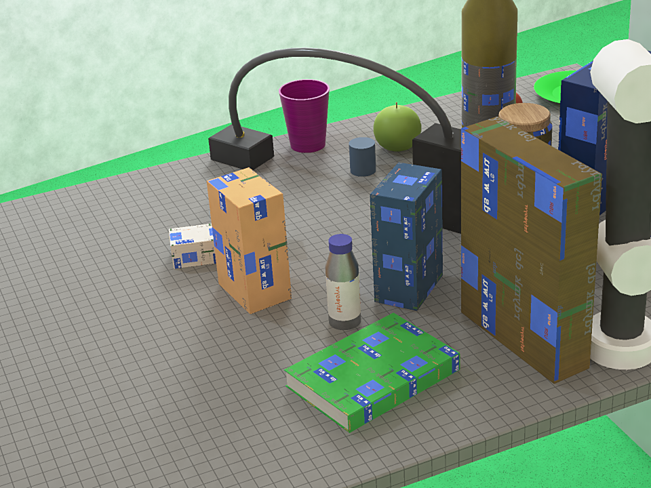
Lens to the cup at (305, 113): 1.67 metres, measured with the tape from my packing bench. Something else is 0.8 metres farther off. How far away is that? 2.47 metres
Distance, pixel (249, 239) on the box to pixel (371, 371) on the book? 0.21 metres
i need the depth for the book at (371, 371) 1.24 metres
